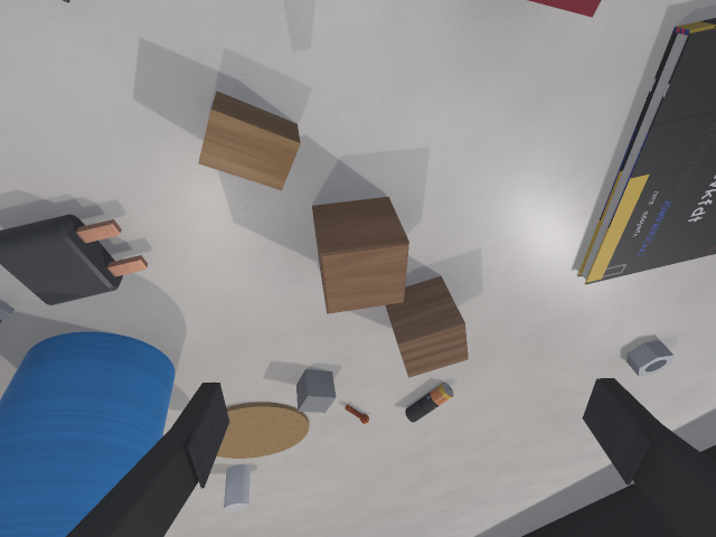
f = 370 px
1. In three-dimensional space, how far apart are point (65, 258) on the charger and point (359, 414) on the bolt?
0.26 m.
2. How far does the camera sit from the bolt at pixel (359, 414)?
0.339 m.
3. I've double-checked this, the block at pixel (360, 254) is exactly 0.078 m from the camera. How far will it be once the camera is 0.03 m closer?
0.048 m.
